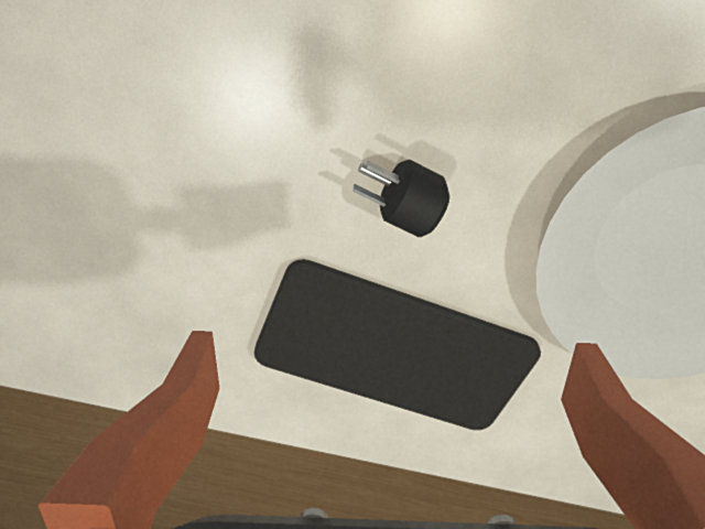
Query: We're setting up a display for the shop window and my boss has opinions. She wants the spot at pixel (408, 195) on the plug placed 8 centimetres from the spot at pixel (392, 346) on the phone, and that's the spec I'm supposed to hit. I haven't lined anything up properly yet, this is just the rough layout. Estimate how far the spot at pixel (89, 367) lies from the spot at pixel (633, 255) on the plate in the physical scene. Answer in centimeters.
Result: 31.3
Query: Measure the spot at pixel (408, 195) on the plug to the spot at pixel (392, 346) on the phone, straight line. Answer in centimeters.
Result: 10.7
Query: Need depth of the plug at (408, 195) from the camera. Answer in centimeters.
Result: 26.2
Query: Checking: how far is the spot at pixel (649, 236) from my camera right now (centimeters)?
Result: 30.6
